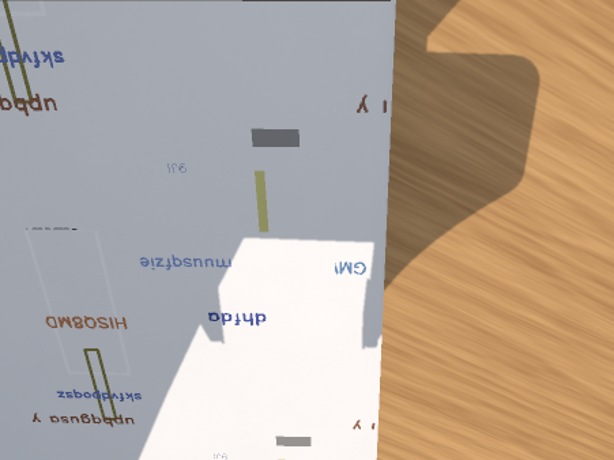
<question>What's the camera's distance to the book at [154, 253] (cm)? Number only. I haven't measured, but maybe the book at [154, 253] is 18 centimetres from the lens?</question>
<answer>15.1</answer>
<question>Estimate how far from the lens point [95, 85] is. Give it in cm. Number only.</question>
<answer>13.2</answer>
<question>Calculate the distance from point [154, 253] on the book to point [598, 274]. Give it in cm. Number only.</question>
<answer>11.1</answer>
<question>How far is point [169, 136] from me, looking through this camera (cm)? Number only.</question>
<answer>13.6</answer>
